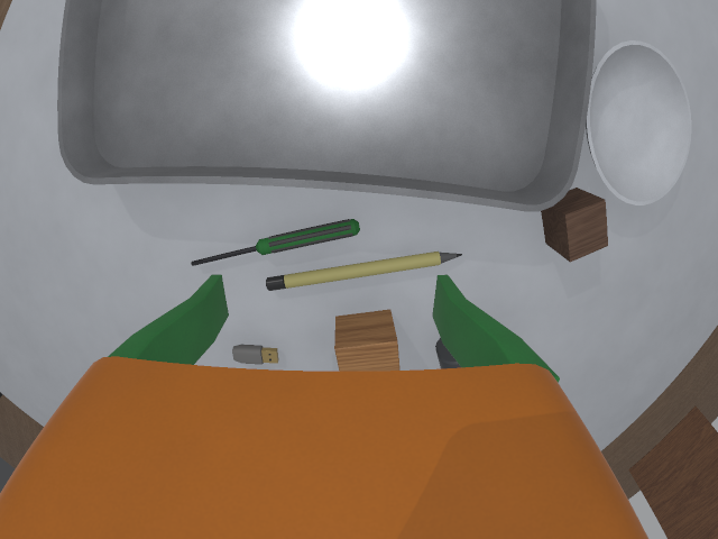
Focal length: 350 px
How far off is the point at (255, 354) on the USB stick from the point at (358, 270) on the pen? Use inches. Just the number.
4

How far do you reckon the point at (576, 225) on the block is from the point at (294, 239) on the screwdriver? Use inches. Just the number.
7

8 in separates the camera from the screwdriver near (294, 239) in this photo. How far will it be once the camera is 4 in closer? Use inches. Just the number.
4

